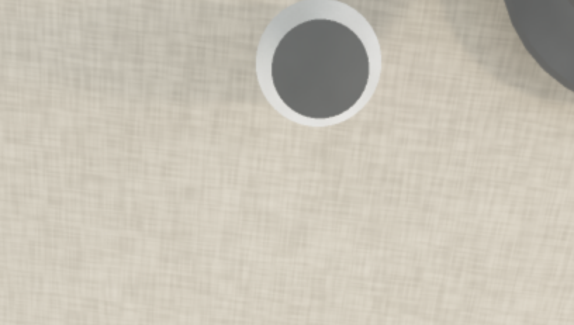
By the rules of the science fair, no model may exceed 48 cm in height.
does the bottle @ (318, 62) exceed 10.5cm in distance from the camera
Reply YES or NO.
YES.
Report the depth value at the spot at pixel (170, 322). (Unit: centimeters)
About 30.7cm.
